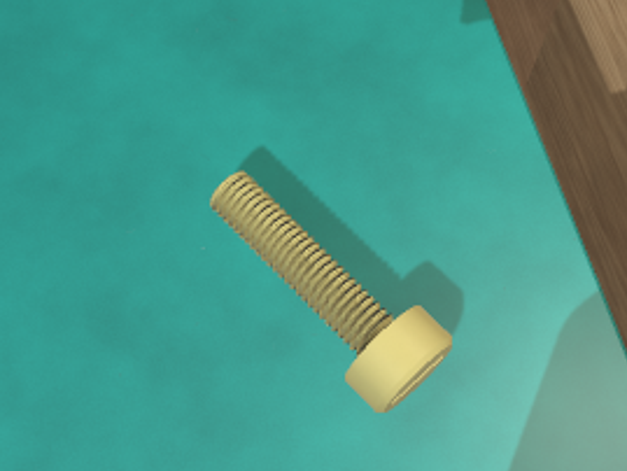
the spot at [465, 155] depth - 391 millimetres
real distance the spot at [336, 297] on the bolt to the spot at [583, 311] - 98 millimetres
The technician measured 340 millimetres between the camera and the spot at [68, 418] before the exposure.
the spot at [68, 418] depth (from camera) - 340 millimetres
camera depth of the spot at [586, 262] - 368 millimetres
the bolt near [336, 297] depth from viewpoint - 334 millimetres
